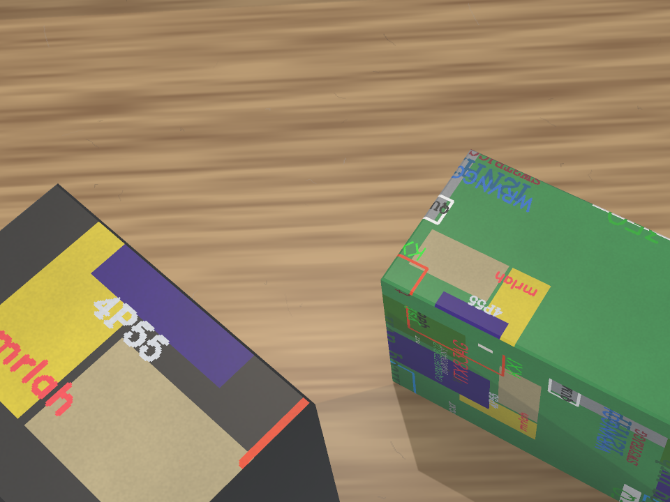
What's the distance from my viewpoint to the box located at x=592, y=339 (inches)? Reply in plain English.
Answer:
Around 14.6 in.
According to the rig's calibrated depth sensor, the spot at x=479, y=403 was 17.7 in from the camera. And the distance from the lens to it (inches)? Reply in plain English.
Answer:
The depth is 17.7 in.
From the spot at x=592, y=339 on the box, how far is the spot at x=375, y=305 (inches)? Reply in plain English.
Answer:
I get 4.9 in.
